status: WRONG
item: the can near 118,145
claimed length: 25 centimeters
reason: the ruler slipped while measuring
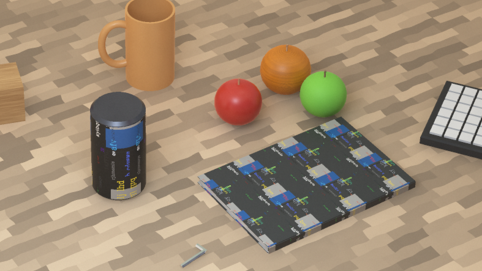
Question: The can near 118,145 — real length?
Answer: 13 centimeters

